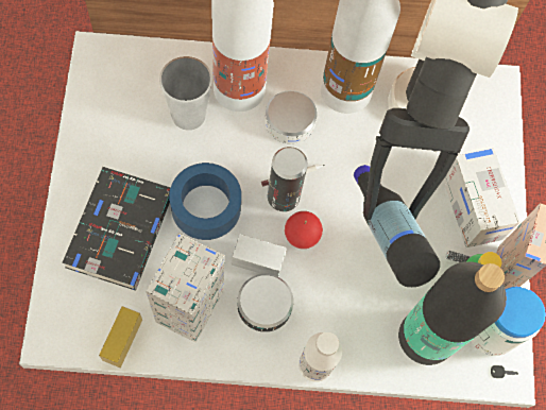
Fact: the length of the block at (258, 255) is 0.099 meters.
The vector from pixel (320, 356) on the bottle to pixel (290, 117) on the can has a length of 0.564 meters.
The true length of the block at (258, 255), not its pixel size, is 0.099 meters.
